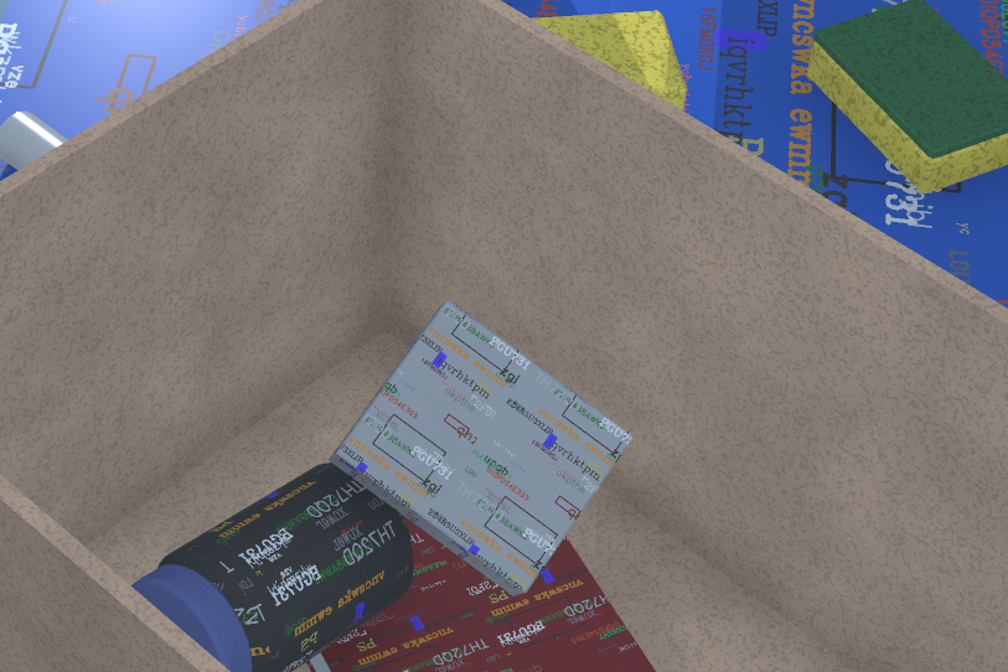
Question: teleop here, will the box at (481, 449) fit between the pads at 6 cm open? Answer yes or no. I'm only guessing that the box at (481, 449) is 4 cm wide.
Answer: No.

